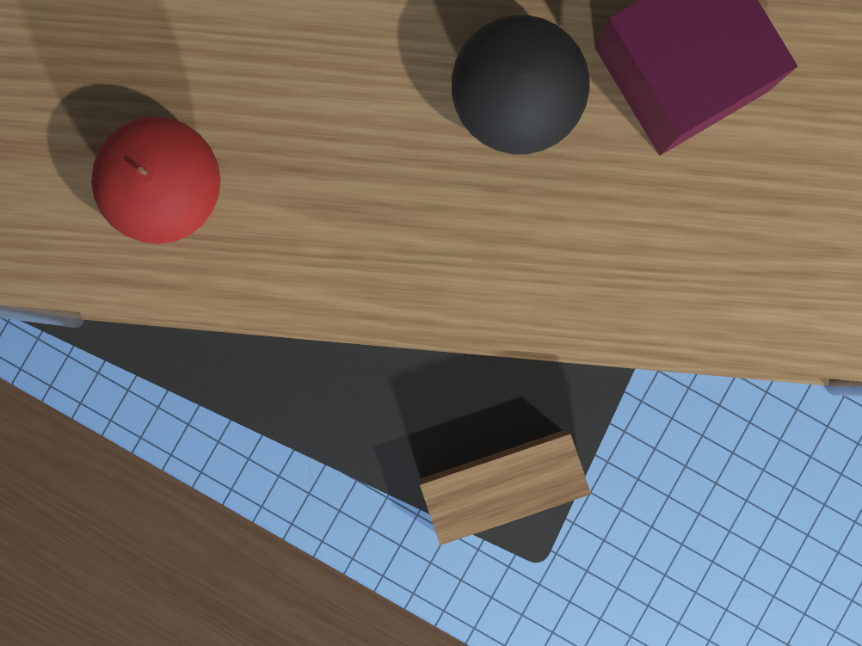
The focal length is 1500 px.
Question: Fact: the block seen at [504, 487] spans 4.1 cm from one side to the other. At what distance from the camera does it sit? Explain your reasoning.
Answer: Physical size: about 4.1 cm, as given
Opposite edges: (493, 454), (515, 519)
Apparent size = sqrt((515 - 493)^2 + (519 - 454)^2) = 69 px
Distance from the camera = focal length * physical size / apparent size = 1500 * 4.1 / 69 = 89.1 cm
